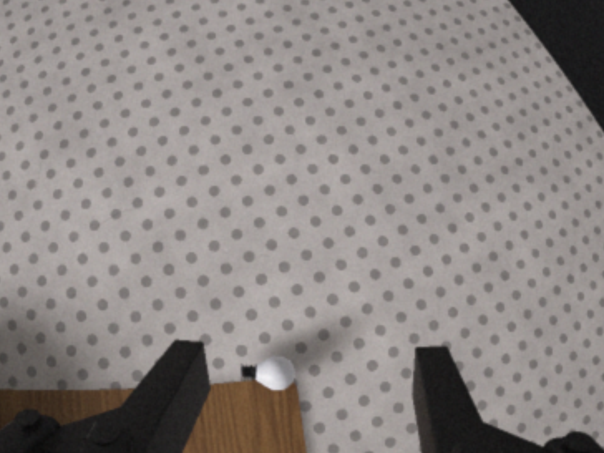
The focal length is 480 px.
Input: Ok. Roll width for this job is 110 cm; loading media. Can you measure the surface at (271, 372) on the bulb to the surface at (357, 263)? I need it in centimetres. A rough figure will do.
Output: Just about 12 cm.
